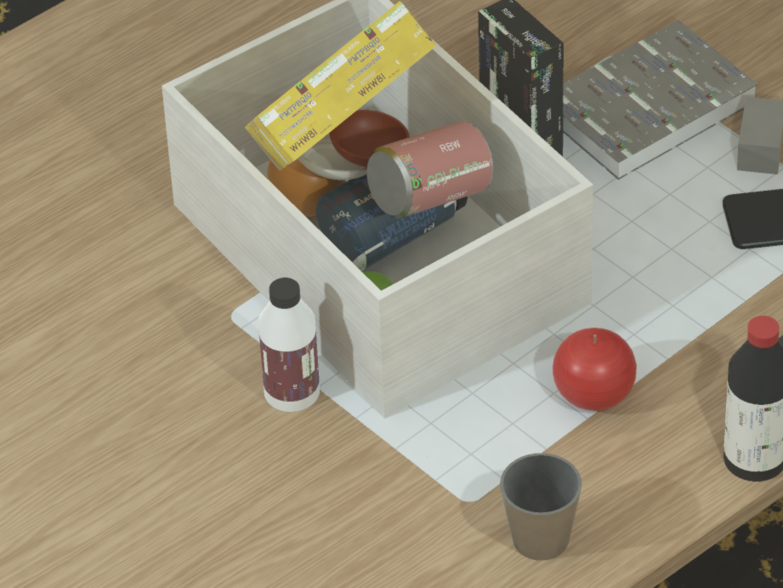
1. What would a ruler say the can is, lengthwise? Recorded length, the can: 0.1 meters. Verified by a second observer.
0.1 meters
